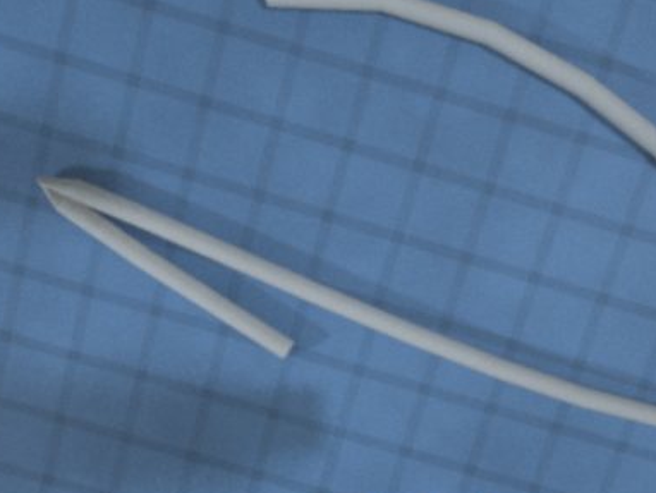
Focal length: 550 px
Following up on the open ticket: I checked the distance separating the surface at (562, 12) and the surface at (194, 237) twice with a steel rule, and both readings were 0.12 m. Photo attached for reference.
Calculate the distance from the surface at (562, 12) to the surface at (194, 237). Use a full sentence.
Measured in 3D, the distance from the surface at (562, 12) to the surface at (194, 237) is 0.12 m.
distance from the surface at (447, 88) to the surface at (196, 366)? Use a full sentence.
The vector from the surface at (447, 88) to the surface at (196, 366) has a length of 0.111 m.
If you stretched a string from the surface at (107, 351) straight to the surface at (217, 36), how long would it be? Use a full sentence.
In the real scene, the surface at (107, 351) and the surface at (217, 36) are separated by 0.098 m, point to point.
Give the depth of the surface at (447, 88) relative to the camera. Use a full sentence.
Along the camera's viewing axis, the surface at (447, 88) is 0.153 m out.
